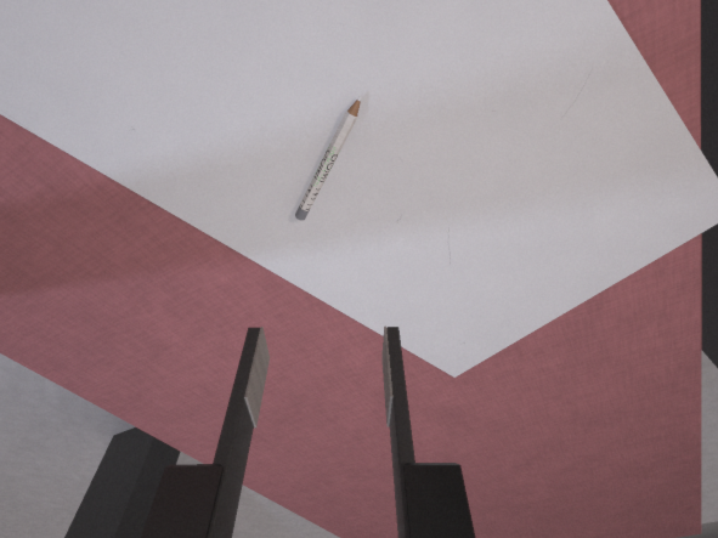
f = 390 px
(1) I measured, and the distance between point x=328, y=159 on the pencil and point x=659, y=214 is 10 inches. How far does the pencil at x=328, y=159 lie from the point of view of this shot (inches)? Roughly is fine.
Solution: approximately 10 inches
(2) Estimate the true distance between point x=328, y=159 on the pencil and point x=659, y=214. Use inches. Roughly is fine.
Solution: 10 inches
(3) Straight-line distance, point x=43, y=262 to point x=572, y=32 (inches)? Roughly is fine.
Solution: approximately 16 inches
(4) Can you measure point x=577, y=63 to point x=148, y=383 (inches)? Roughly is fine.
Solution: approximately 19 inches
